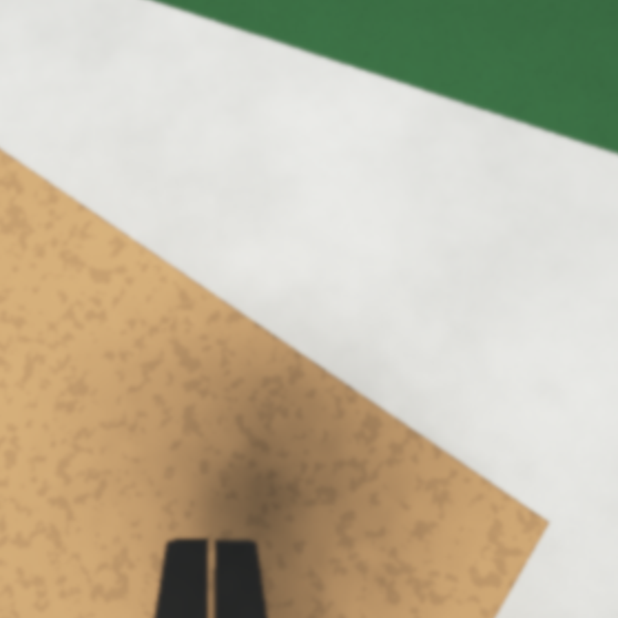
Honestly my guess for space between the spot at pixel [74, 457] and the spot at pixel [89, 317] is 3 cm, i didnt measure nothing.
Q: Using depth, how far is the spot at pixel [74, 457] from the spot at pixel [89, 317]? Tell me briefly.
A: About 4 cm apart.
